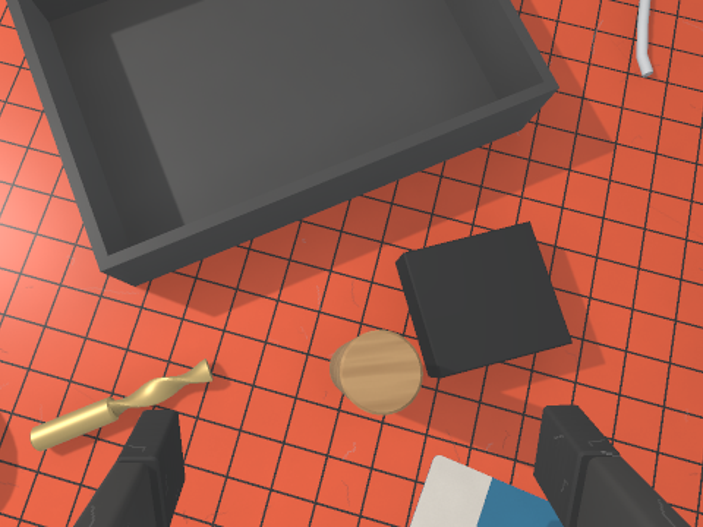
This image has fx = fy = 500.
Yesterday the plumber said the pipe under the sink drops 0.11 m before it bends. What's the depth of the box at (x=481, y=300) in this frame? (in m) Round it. 0.23 m
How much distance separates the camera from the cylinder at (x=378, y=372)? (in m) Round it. 0.15 m
